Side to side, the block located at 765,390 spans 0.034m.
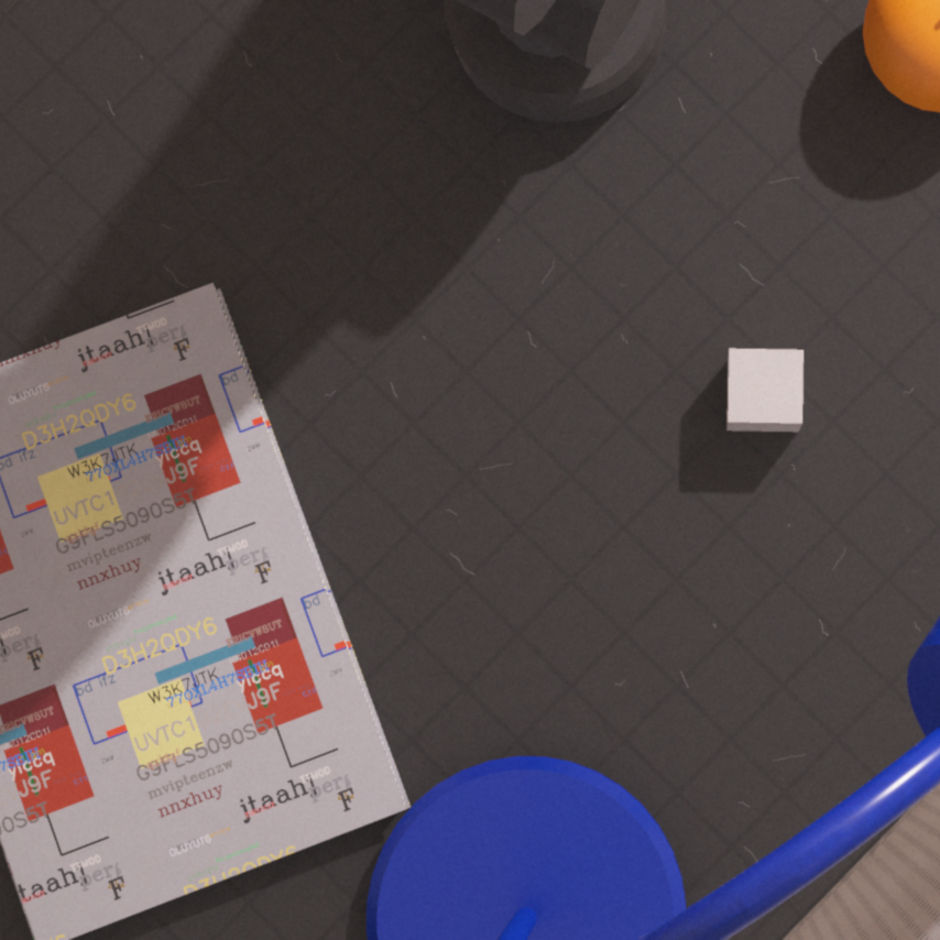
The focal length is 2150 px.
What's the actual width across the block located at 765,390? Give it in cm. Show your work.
True size = 3.4 cm (given)
Answer: 3.4 cm
